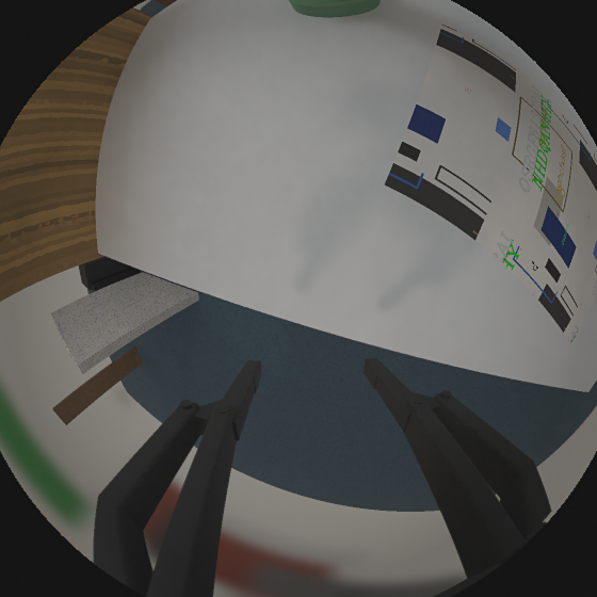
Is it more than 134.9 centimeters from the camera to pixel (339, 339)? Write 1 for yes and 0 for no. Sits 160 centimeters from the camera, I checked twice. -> 1
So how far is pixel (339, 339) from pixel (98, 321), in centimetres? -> 201.5 centimeters
